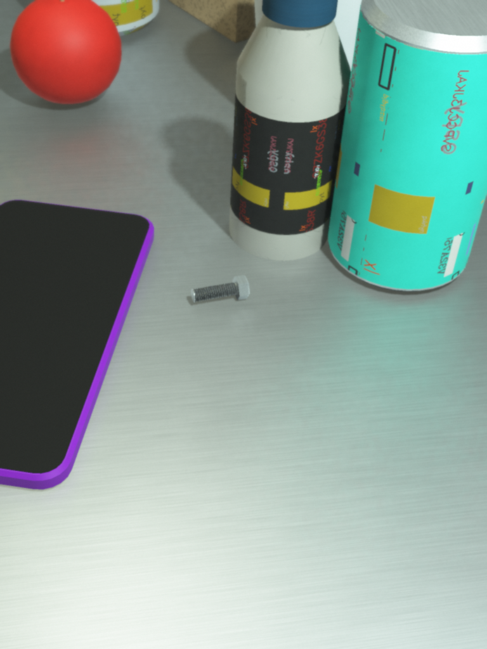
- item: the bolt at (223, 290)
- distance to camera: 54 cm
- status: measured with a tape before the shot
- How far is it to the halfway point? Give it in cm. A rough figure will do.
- 27 cm.
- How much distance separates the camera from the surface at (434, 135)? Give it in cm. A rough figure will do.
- 48 cm.
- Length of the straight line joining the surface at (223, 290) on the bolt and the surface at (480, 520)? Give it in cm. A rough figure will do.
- 20 cm.
